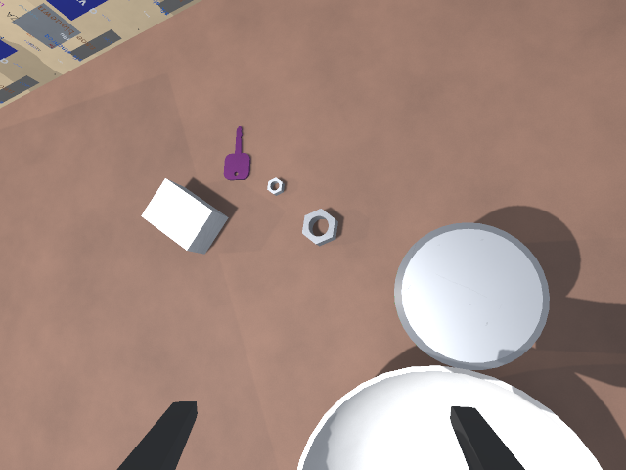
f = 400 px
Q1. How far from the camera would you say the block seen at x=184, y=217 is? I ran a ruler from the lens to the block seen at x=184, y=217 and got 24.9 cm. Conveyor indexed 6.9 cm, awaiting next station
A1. 24.9 cm.

